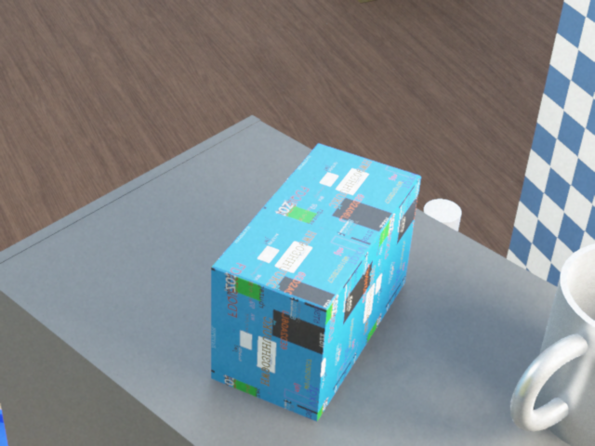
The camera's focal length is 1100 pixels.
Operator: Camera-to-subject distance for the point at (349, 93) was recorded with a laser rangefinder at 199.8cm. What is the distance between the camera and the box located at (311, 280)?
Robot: 38.9cm
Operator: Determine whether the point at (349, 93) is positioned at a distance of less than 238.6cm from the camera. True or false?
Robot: True
